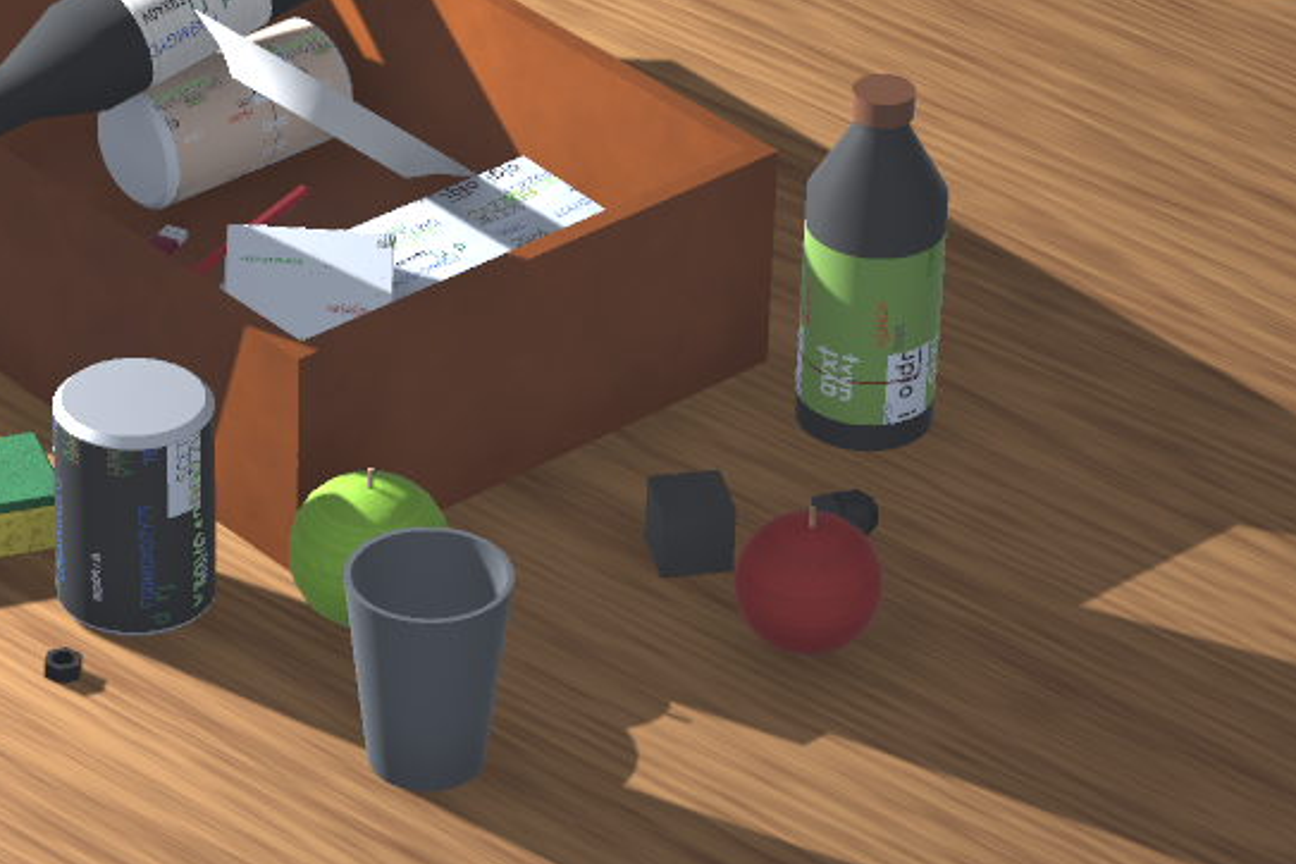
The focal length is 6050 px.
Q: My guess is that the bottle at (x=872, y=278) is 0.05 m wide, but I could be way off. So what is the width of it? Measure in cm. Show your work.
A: Distance from the camera ≈ 288.3 cm
Edge pixels: (802, 258), (940, 266)
Span in pixels = sqrt((940 - 802)^2 + (266 - 258)^2) = 138 px
True span = distance from the camera * span in pixels / focal length = 288.3 * 138 / 6050 = 6.6 cm
